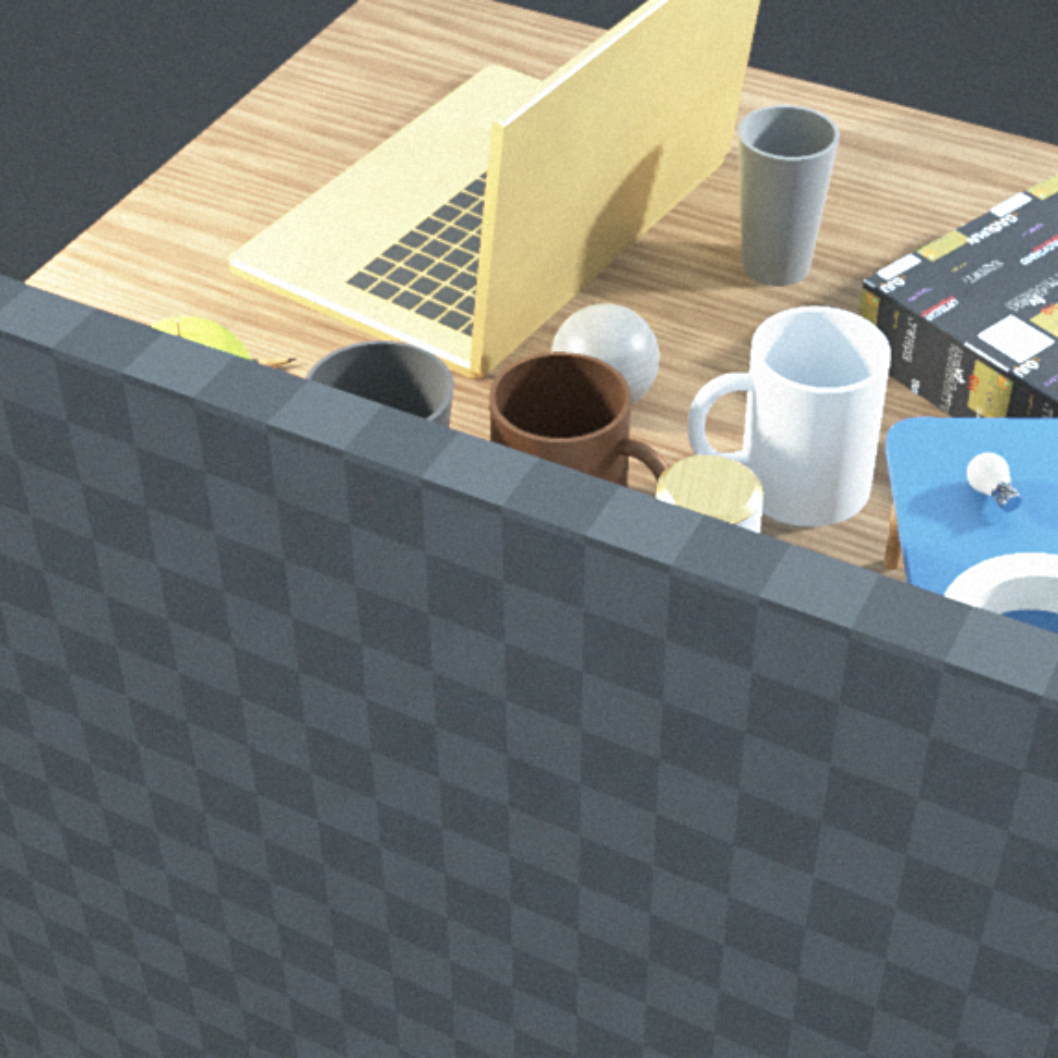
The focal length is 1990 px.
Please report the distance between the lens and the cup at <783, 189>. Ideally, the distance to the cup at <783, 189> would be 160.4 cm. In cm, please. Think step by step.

Physical size: about 11.7 cm
Endpoints: (788, 106), (788, 283)
Apparent size = 283 - 106 = 177 px
Distance = focal length * physical size / apparent size = 1990 * 11.7 / 177 = 131.5 cm
